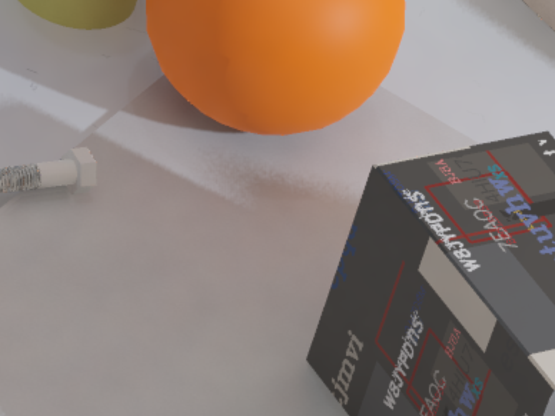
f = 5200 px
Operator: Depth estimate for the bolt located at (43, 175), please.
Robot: approx. 1.59 m
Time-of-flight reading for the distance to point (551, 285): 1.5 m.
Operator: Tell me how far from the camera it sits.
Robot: 1.5 m
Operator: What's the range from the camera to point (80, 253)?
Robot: approx. 1.58 m
